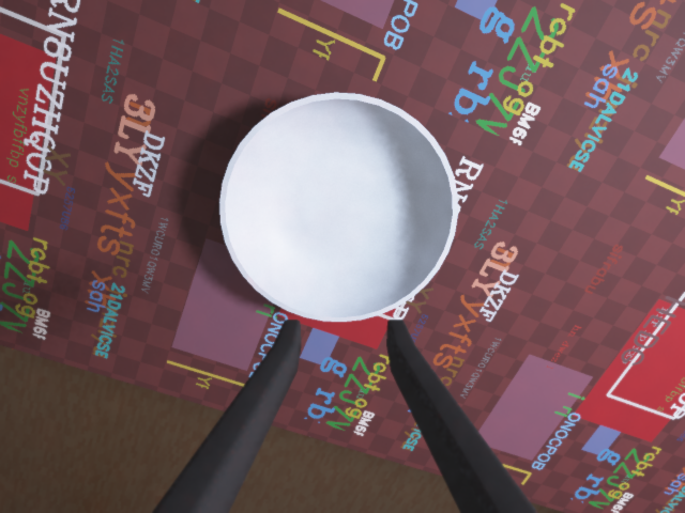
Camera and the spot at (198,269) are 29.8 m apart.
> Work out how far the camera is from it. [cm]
It looks closer to 29.8 cm, so I'd double-check that 29.8 m.
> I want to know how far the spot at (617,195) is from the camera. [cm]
approximately 28.6 cm
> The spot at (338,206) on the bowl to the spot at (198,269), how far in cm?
approximately 10.2 cm
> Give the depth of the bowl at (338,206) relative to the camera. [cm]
approximately 28 cm
